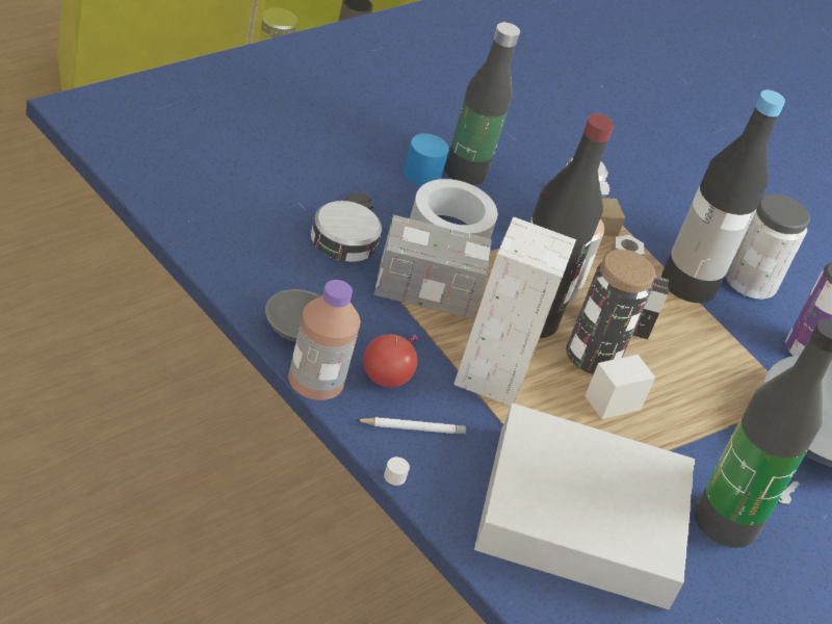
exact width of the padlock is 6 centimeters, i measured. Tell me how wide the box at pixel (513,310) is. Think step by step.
Depth ~ 169.7 cm
Opposite edges: (482, 300), (543, 323)
Span in the image = sqrt((543 - 482)**2 + (323 - 300)**2) = 65 px
Focal length ~ 1540 px
Physical span = depth * span in the image / focal length = 169.7 * 65 / 1540 = 7.2 cm
